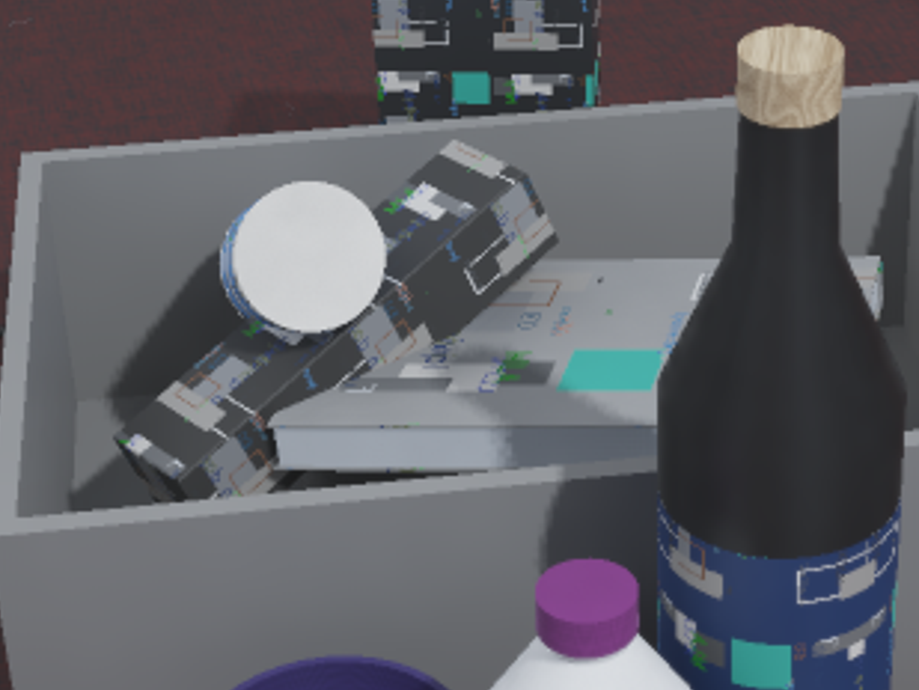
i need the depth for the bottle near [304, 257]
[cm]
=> 95.6 cm
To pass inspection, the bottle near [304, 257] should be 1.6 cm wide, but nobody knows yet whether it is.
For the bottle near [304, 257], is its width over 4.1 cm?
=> yes
